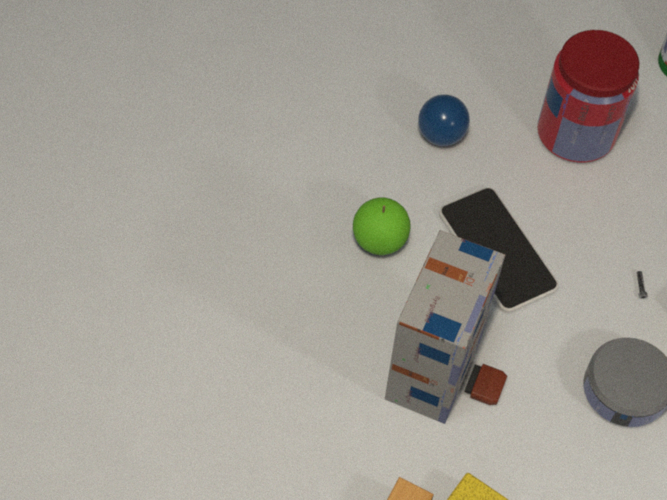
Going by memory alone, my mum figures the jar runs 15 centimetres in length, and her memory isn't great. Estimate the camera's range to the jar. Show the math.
Real size: about 14.7 cm
Endpoints: (567, 159), (609, 32)
Size in the image = sqrt((609 - 567)^2 + (159 - 32)^2) = 134 px
Focal length: about 1320 px
Depth = focal length * real size / size in the image = 1320 * 14.7 / 134 = 144.8 cm
